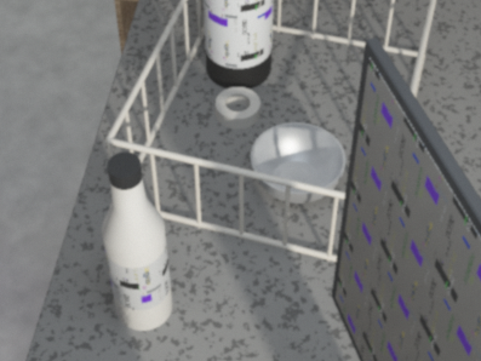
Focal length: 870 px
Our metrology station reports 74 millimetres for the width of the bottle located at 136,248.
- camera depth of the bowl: 1379 millimetres.
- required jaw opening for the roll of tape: 72 millimetres.
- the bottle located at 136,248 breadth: 74 millimetres.
